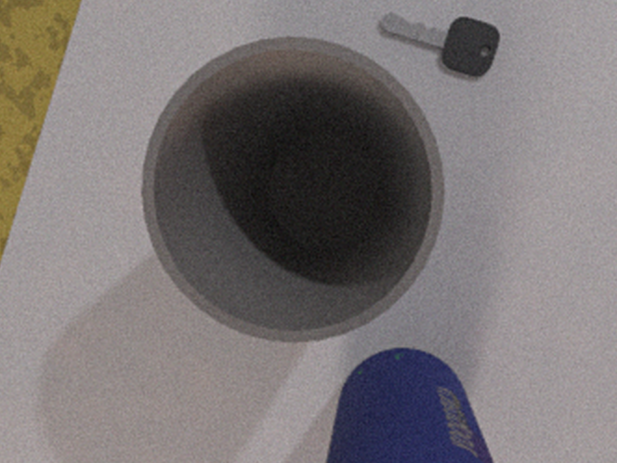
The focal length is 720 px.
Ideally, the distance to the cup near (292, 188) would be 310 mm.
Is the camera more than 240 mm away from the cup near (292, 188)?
Yes.
